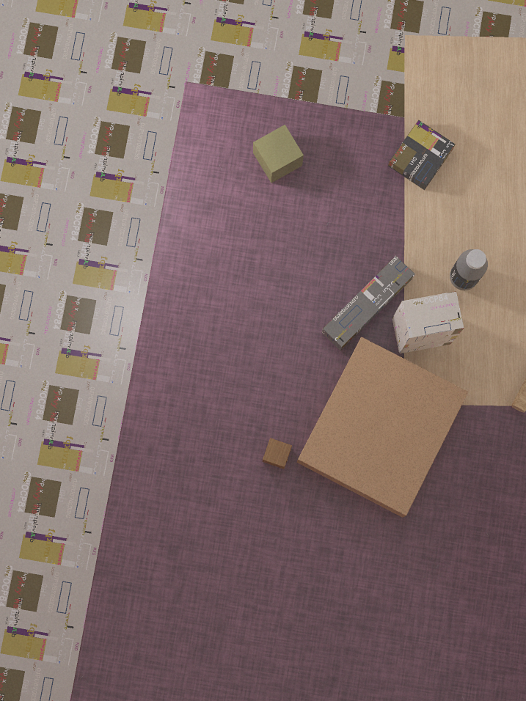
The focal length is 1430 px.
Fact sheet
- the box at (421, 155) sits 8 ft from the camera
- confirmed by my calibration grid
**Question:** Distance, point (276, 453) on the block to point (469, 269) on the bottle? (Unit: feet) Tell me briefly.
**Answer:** I get 1.4 ft.

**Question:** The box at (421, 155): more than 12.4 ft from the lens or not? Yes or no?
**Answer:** no

